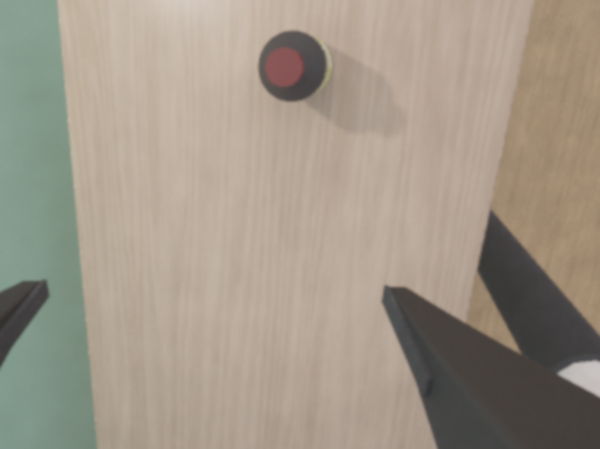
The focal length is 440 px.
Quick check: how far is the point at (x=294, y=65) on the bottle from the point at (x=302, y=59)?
approximately 0.4 inches
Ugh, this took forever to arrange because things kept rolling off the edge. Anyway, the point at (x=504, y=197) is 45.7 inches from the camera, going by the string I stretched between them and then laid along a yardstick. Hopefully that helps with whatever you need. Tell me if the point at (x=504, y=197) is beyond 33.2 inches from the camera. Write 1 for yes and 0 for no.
1
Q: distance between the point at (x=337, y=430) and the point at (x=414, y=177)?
approximately 14.4 inches
